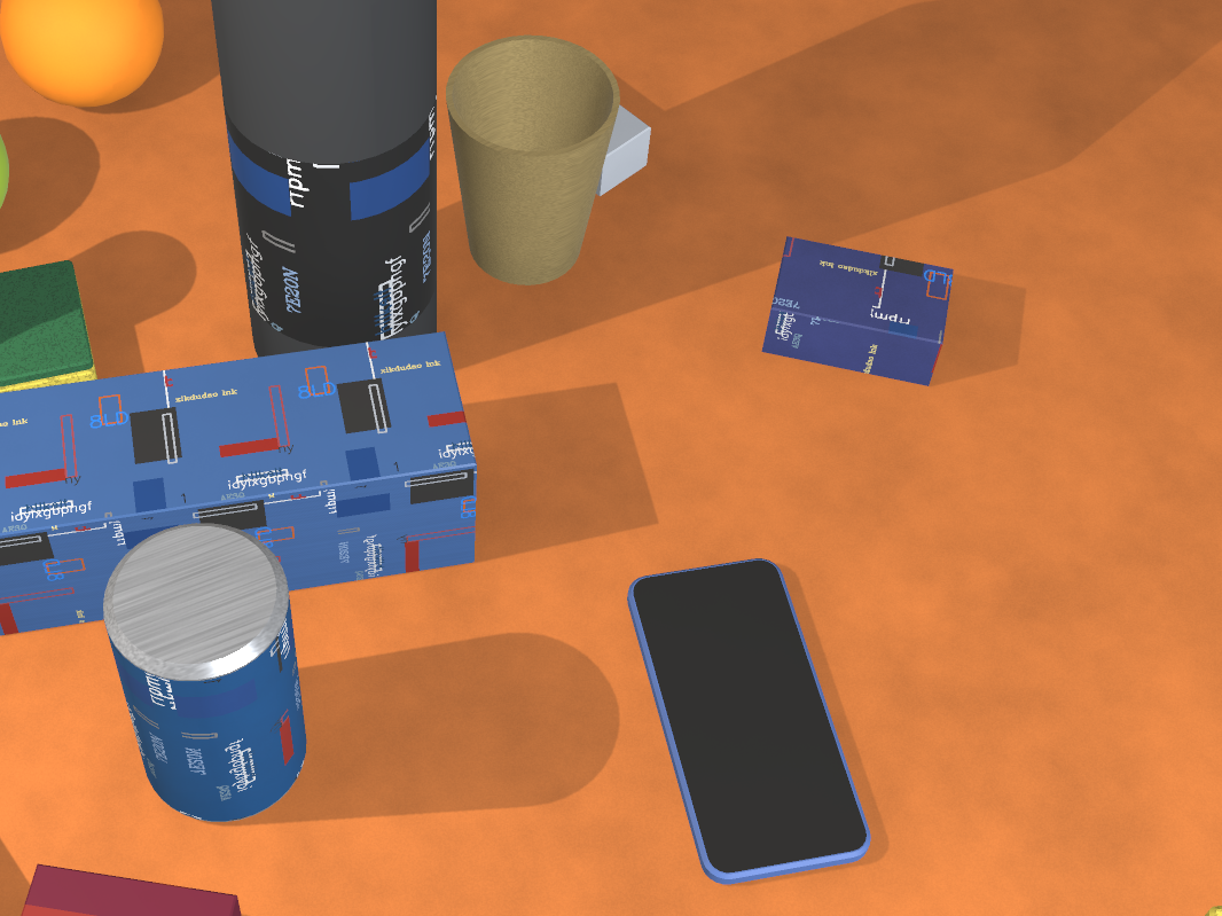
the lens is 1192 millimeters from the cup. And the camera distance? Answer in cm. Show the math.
Distance from the camera = 119.2 cm, as given
Answer: 119.2 cm
